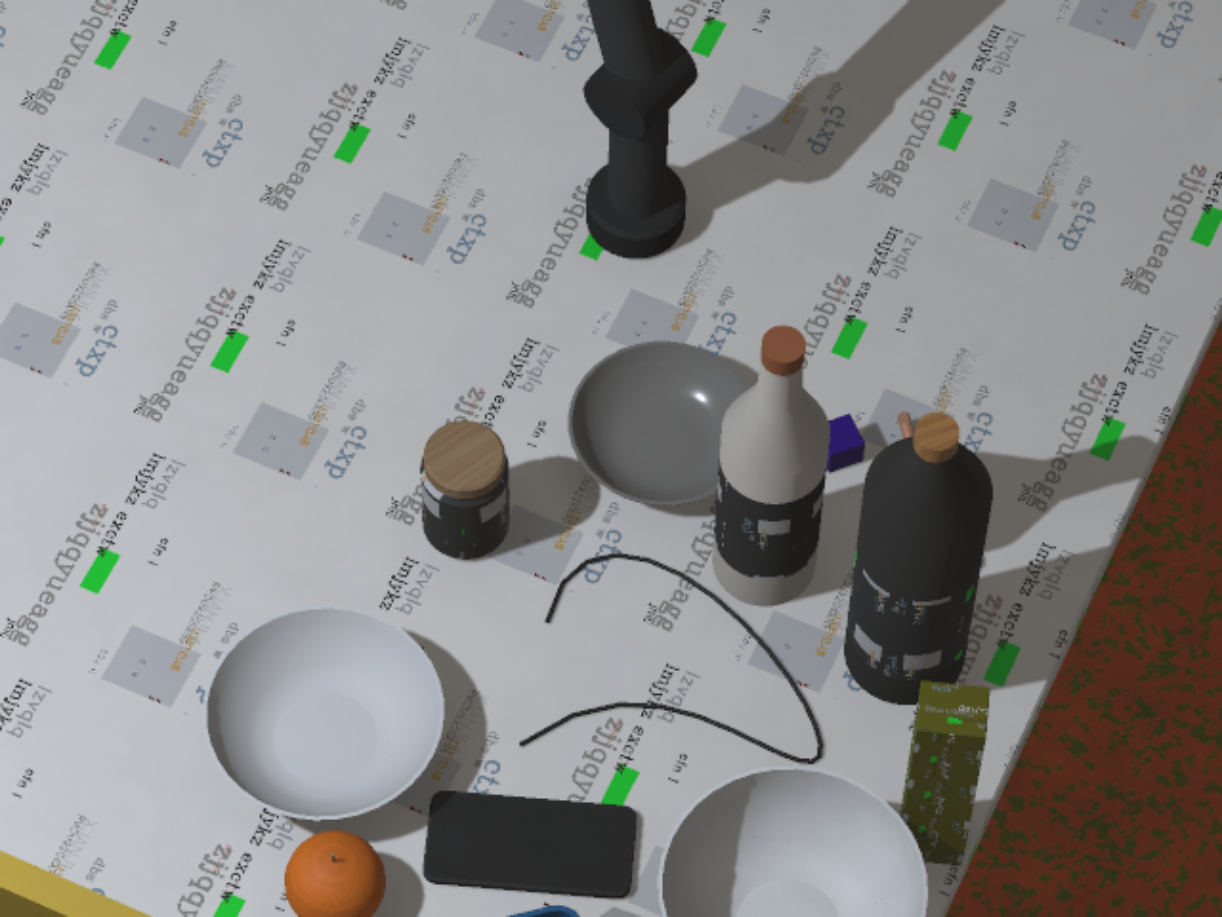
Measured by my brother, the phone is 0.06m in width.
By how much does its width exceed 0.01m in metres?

0.05m

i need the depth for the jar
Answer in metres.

2.88m

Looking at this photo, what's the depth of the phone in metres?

2.85m

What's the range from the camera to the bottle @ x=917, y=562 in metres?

2.75m

